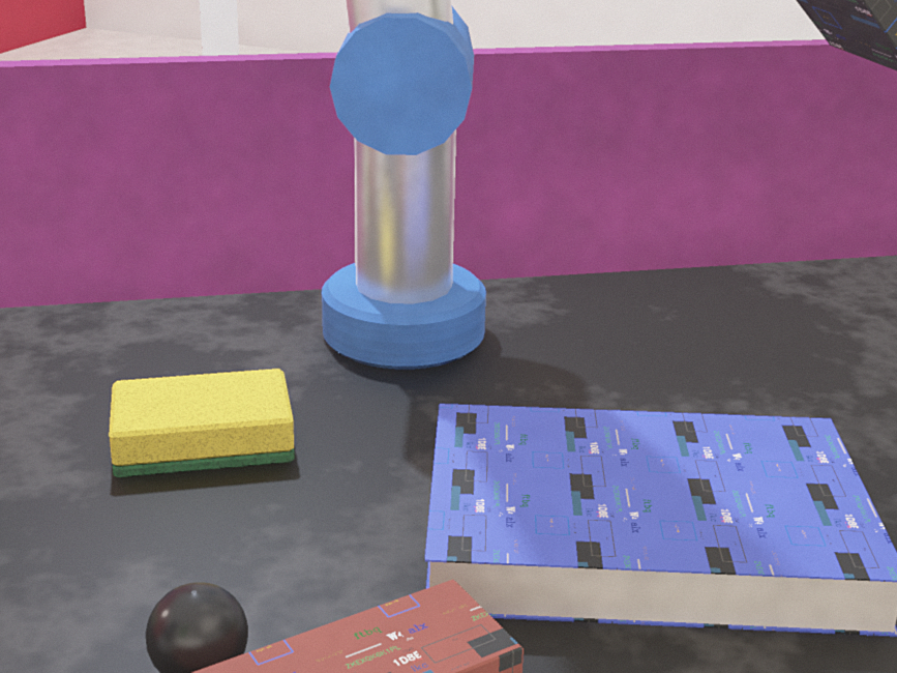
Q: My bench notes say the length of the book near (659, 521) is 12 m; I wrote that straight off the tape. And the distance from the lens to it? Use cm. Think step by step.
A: 12 m can't be right, so I'll go by the picture.
Physical span ≈ 20.0 cm
Edges: (429, 507), (883, 528)
Span in the image = √((883 - 429)² + (528 - 507)²) = 454 px
Focal length ≈ 1250 px
Distance = focal length × physical span / span in the image = 1250 × 20.0 / 454 = 55.1 cm
